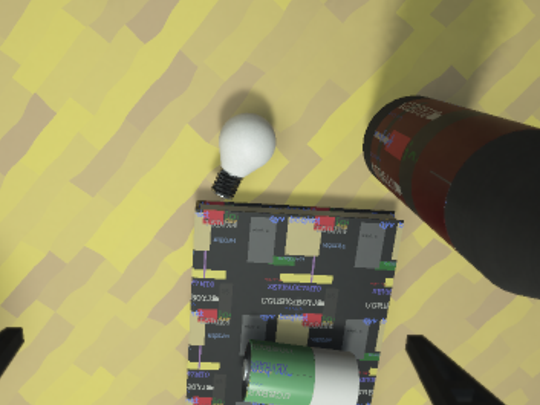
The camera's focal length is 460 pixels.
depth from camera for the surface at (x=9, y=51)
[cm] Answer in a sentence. It's 23 centimeters away.
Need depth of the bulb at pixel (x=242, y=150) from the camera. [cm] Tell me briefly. Approximately 22.9 centimeters.
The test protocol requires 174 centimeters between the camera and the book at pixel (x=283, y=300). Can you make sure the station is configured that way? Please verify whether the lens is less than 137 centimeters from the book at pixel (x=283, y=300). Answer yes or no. yes
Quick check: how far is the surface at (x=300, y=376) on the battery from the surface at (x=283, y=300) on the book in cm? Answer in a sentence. It comes to 4.2 centimeters.
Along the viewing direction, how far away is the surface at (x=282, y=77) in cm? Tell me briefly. Depth: 24.8 centimeters.
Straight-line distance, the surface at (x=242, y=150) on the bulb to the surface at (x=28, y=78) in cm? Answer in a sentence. I get 12 centimeters.
